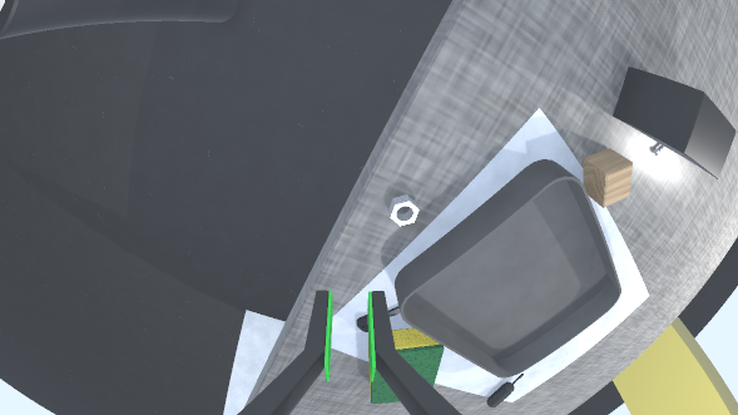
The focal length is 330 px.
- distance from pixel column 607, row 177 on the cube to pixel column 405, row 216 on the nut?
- 169 mm
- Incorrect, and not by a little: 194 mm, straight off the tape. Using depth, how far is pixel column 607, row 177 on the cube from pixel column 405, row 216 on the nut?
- 194 mm
